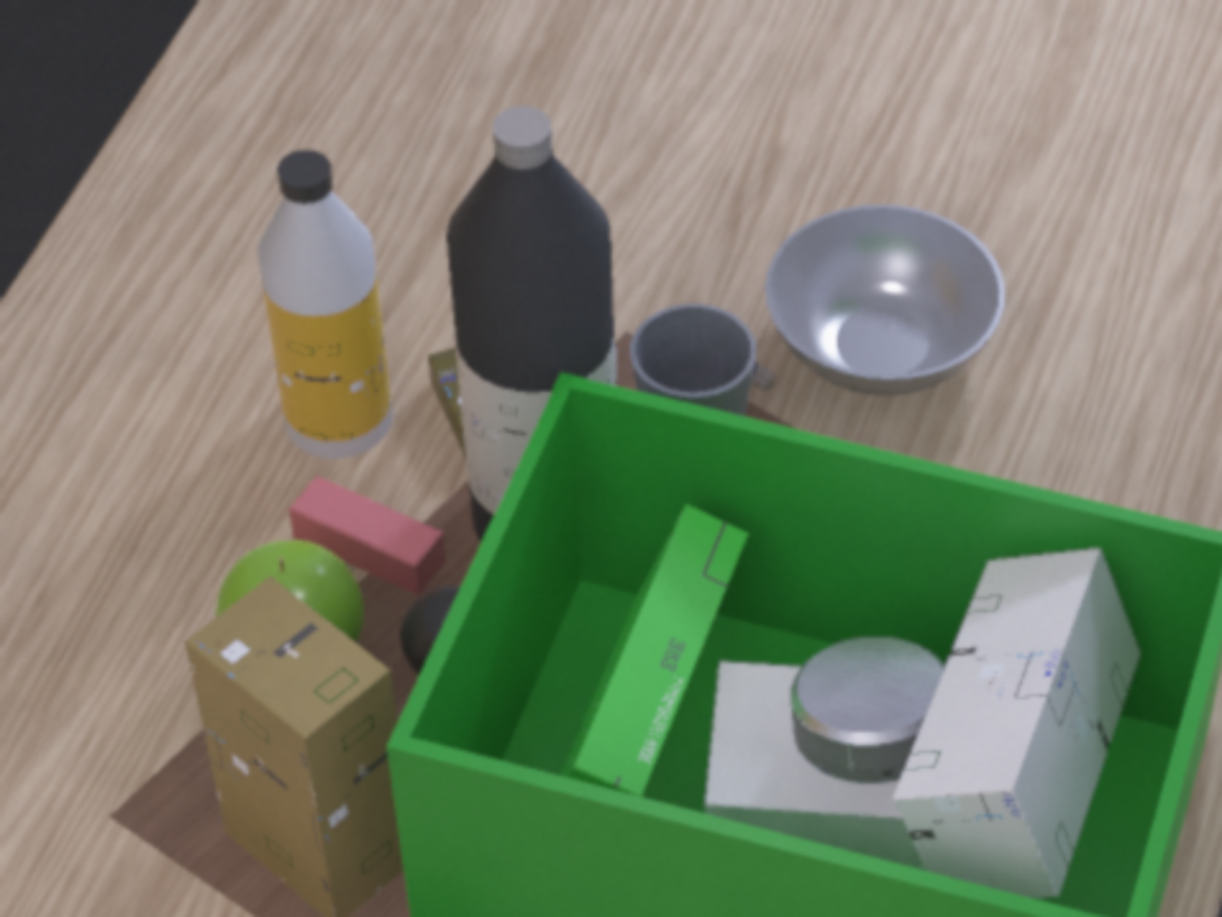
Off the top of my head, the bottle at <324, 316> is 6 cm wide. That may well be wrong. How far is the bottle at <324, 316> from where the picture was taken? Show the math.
True size ≈ 6.2 cm
Edge pixels: (267, 310), (377, 296)
Apparent size = √((377 - 267)² + (310 - 296)²) = 111 px
Focal length ≈ 3170 px
Depth = focal length × true size / apparent size = 3170 × 6.2 / 111 = 177.1 cm
